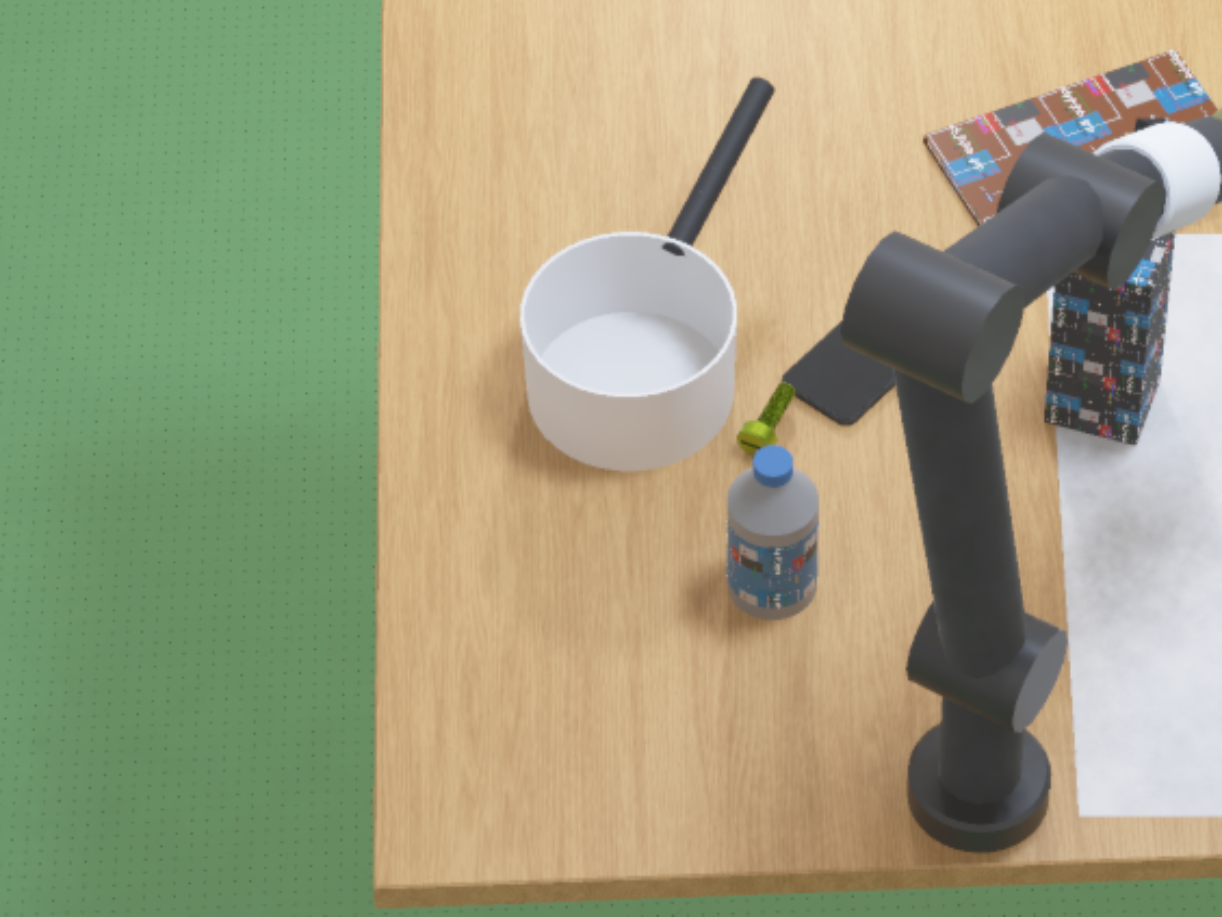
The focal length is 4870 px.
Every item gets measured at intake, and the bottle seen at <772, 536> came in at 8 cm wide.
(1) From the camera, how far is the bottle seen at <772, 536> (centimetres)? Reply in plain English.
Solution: That's 436 cm.
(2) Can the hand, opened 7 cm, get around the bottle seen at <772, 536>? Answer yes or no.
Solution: No
